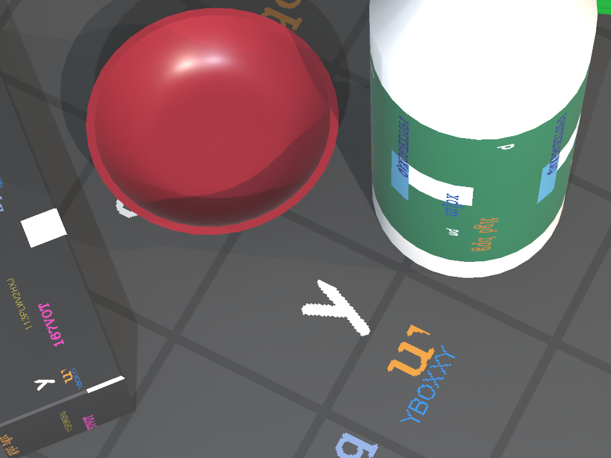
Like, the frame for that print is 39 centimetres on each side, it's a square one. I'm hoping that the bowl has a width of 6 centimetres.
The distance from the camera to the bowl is 78 centimetres.
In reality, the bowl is 9 centimetres wide.
